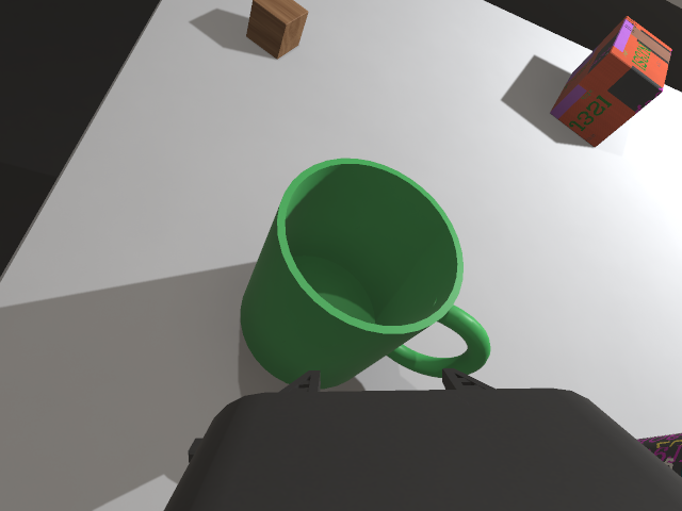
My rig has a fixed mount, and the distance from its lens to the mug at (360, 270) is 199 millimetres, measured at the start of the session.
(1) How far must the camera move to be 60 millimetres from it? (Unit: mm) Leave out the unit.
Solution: 139
